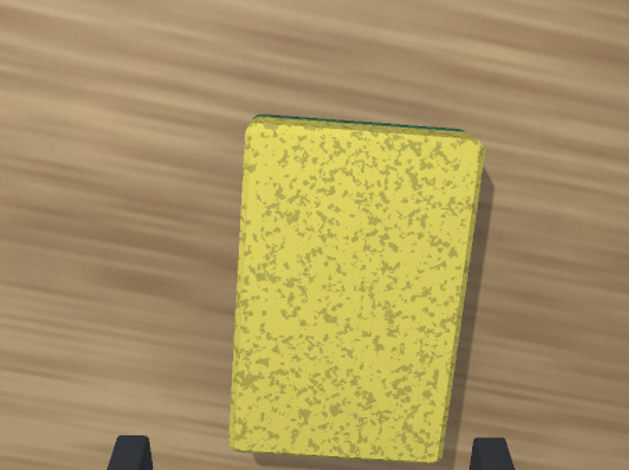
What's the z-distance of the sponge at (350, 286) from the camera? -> 21 cm.
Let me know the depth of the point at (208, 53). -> 21.5 cm.
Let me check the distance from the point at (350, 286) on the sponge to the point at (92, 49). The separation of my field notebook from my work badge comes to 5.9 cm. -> 10.5 cm.
